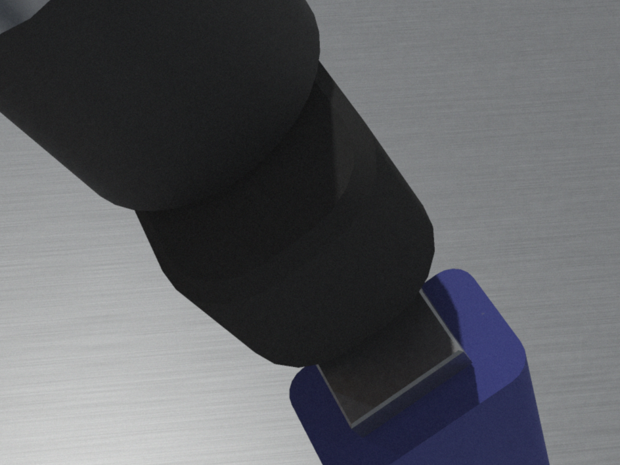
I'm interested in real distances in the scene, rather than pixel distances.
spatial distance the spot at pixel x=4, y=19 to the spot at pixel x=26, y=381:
59.1 centimeters
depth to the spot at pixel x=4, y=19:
10.6 centimeters
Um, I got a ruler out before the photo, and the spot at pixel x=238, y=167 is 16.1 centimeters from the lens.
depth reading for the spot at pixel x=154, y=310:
75.4 centimeters
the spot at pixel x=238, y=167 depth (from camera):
16.1 centimeters
